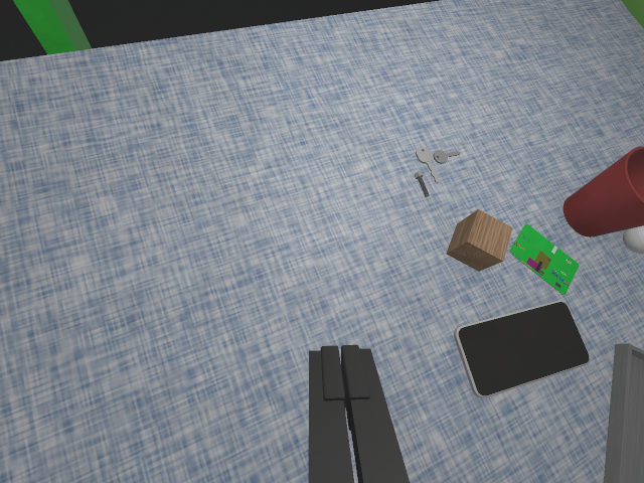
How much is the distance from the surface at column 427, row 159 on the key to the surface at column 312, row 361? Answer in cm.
38.7 cm

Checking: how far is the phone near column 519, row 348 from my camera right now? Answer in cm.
40.1 cm

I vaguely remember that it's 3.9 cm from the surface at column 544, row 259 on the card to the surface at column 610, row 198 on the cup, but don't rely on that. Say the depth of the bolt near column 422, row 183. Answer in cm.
45.1 cm

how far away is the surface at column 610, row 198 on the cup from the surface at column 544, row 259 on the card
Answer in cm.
9.7 cm

